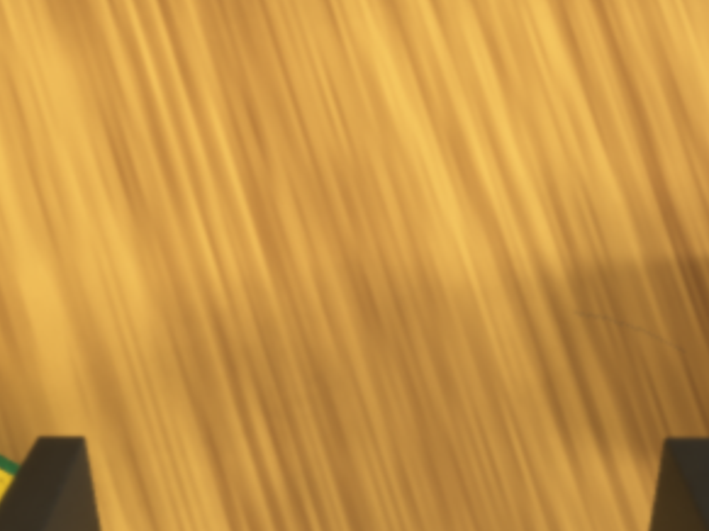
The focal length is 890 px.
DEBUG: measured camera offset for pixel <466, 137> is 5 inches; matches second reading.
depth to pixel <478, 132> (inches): 5
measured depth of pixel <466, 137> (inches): 5
